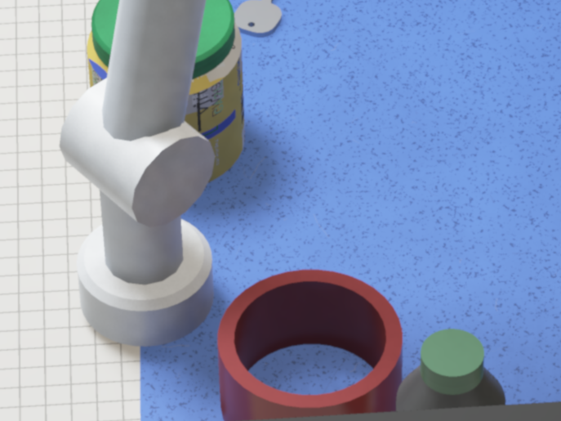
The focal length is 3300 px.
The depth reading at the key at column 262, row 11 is 188 centimetres.
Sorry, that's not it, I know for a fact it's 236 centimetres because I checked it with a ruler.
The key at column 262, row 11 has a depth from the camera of 236 centimetres.
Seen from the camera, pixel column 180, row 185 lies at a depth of 206 centimetres.
